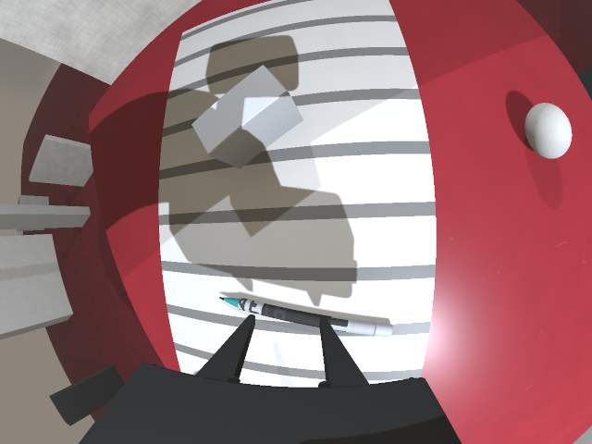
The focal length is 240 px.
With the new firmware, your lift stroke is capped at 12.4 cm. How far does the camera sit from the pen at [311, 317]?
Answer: I'd estimate 15 cm.
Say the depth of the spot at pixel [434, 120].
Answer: It's 13.7 cm away.
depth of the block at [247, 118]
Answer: Roughly 12.2 cm from the viewpoint.
